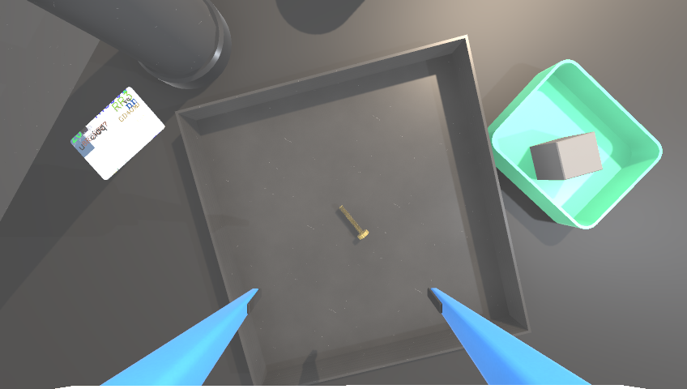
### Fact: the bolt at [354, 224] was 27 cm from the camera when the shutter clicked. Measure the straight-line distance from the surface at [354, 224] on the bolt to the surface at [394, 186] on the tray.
6 cm

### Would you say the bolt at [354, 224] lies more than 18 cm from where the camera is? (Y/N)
Y

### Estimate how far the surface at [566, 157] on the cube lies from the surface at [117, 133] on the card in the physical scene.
44 cm

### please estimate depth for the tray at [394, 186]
28 cm

